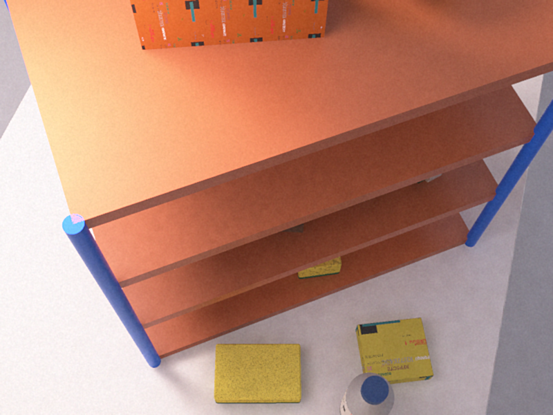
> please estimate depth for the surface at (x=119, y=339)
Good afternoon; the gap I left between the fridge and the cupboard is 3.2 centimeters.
94.5 centimeters
